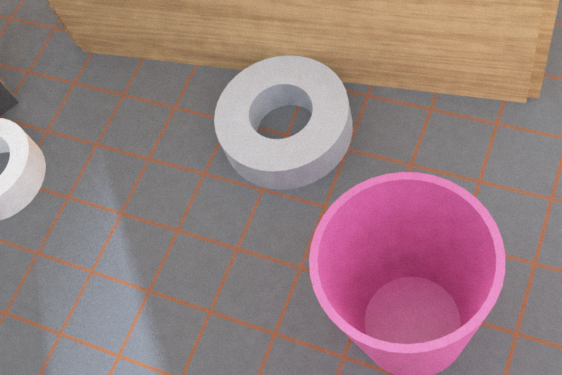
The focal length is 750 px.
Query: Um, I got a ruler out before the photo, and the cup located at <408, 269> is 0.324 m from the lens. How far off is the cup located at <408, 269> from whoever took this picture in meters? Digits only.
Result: 0.324
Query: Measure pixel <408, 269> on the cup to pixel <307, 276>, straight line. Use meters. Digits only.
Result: 0.047
